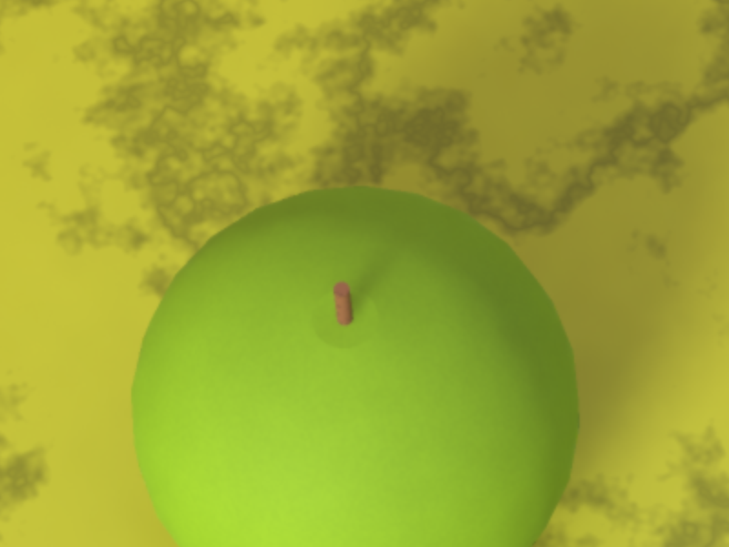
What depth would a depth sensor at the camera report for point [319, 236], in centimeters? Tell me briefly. It's roughly 77.7 cm from the lens.
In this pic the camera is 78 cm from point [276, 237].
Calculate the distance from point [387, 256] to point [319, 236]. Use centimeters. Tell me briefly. It comes to 1.1 cm.
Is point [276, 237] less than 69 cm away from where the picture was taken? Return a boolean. false
